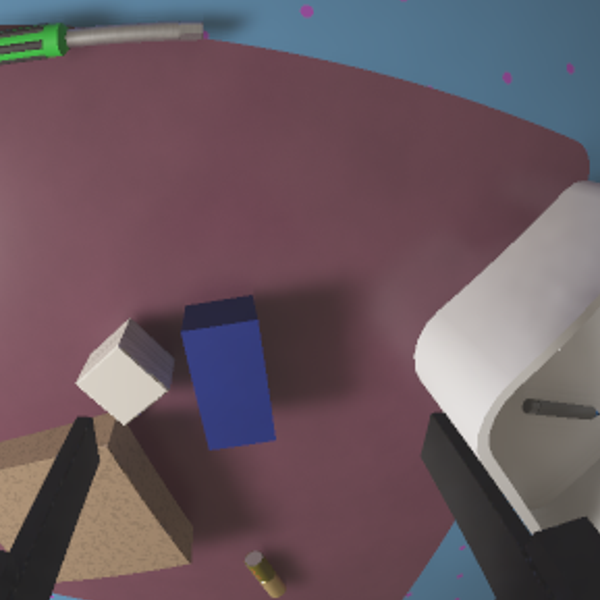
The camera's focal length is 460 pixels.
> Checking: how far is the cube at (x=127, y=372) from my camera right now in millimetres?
192
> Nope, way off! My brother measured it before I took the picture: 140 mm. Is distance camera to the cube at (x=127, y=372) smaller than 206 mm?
yes
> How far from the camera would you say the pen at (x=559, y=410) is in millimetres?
203
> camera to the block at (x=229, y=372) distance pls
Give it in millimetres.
147
